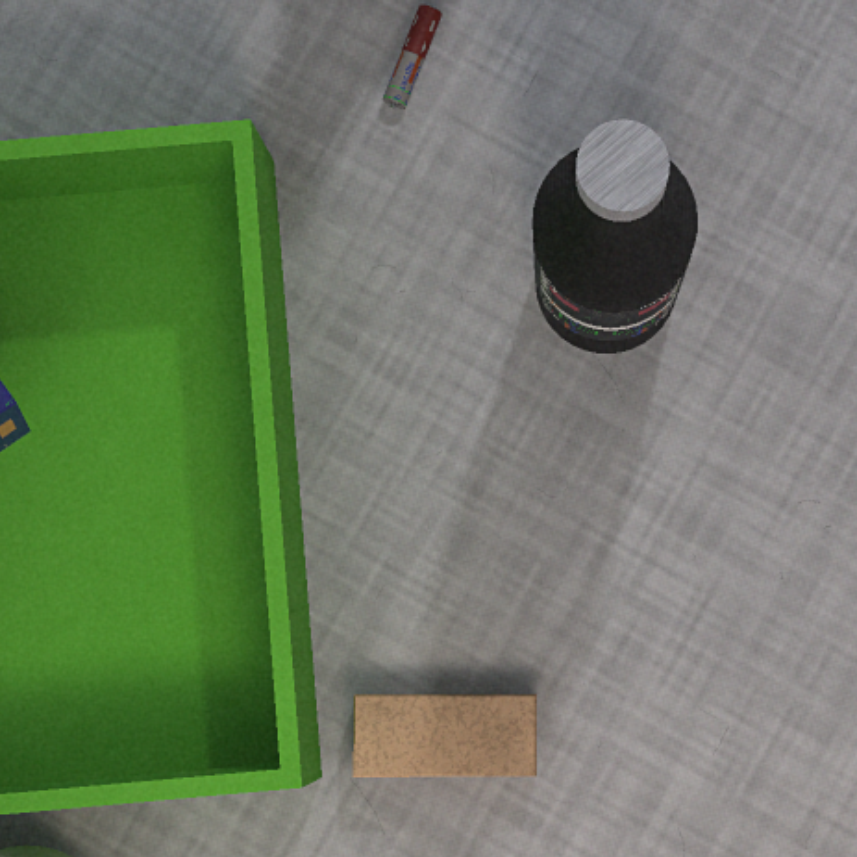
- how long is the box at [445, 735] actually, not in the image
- ~73 millimetres.
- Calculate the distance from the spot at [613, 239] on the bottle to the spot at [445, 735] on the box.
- ~246 millimetres.
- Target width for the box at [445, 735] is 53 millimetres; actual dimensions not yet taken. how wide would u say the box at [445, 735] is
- ~33 millimetres.
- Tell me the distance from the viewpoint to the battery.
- ~957 millimetres.
